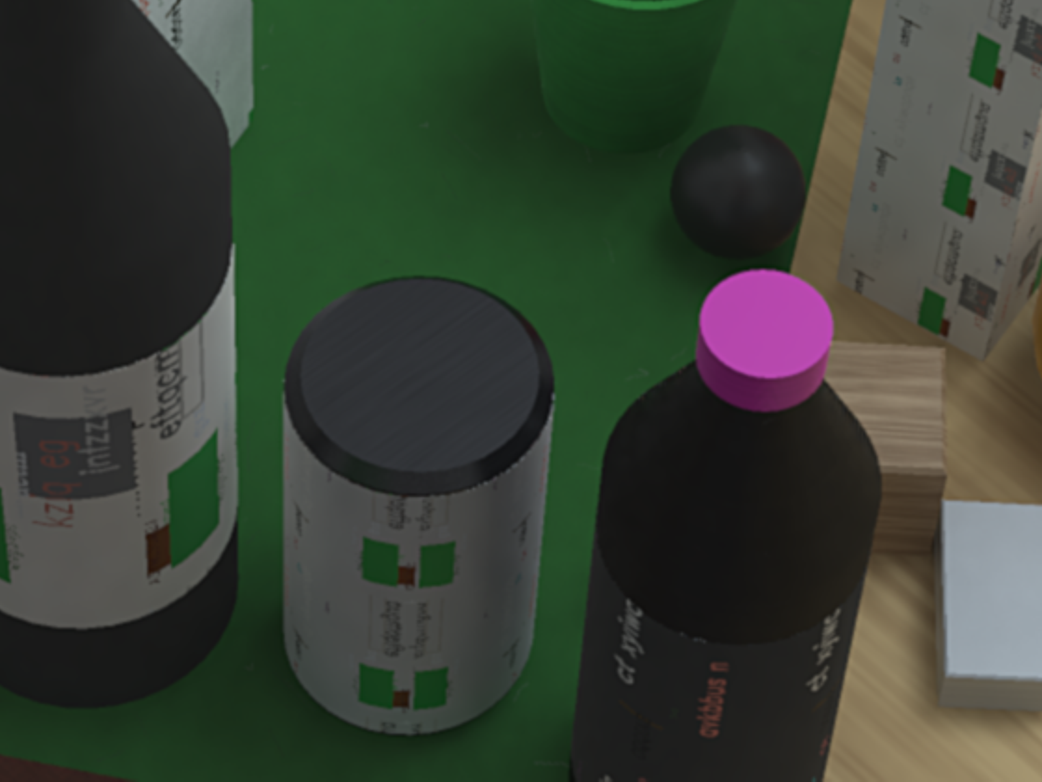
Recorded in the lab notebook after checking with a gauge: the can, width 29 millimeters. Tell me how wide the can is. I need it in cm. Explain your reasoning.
Actual span = 2.9 cm (as stated)
So the width is 2.9 cm.
